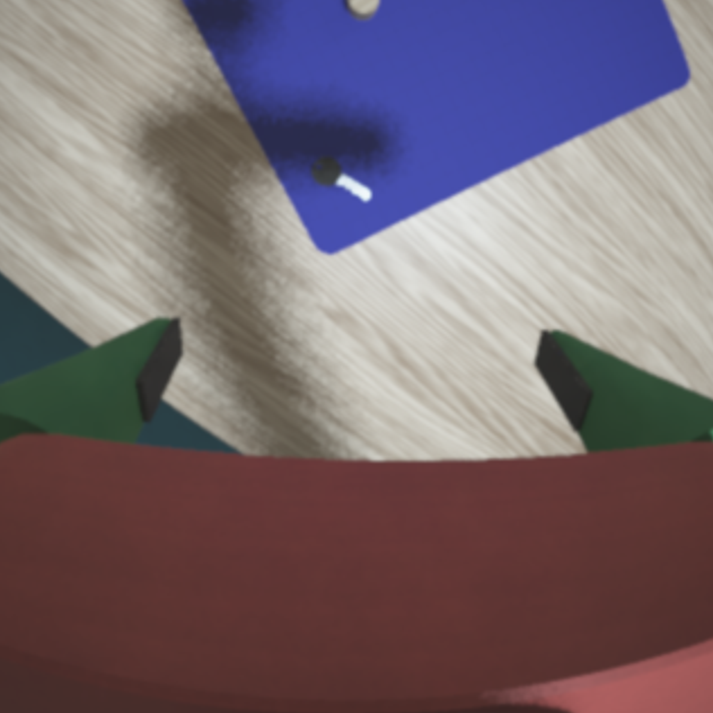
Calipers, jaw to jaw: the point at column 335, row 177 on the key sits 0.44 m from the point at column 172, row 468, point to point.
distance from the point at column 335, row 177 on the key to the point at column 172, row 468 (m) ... 0.44
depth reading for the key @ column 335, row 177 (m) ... 0.473
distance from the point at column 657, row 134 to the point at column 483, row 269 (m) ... 0.245
